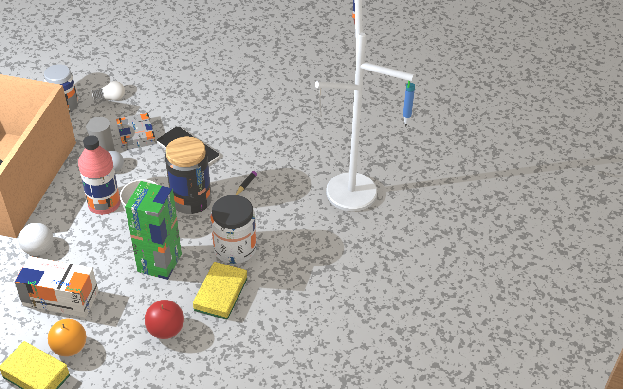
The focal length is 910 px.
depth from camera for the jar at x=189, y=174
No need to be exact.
1.8 meters

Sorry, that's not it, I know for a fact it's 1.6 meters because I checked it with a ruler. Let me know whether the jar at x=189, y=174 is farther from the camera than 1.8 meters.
No

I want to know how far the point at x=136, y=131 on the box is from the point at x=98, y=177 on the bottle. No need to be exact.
0.2 meters

